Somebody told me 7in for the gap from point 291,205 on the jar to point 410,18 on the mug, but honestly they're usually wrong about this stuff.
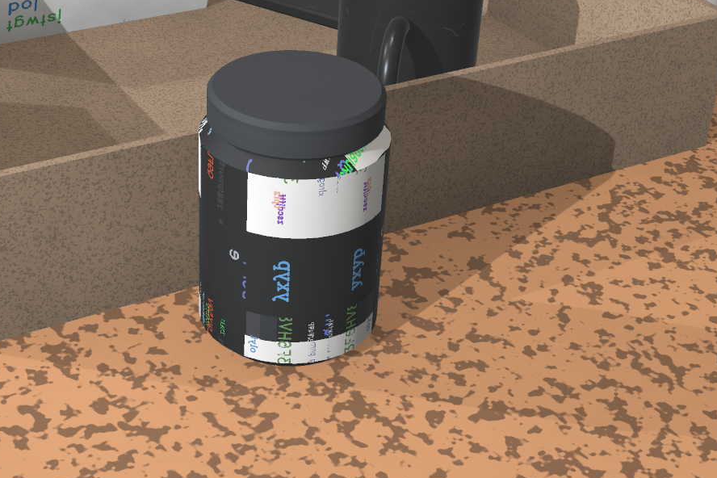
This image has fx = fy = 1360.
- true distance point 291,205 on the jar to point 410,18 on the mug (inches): 7.8
